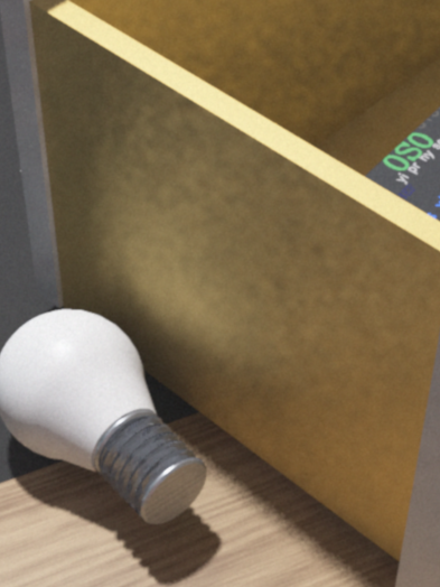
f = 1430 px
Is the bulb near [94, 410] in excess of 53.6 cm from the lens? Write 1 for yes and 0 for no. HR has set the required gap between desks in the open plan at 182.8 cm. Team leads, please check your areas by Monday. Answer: 0
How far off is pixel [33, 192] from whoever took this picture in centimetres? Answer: 47.2 cm
